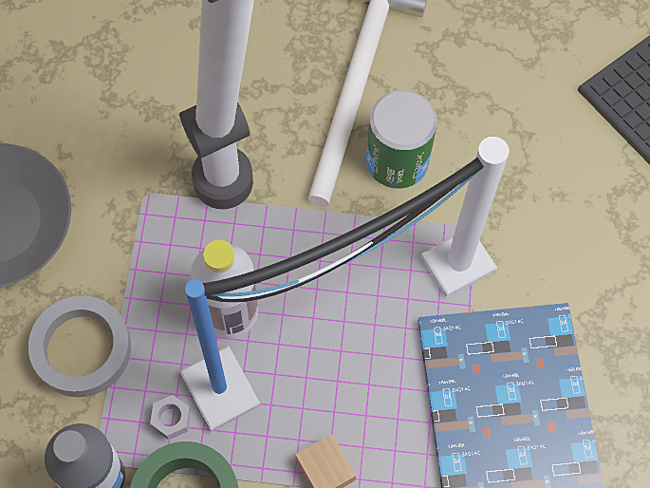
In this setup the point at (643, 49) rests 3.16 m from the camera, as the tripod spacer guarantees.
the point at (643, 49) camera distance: 3.16 m.
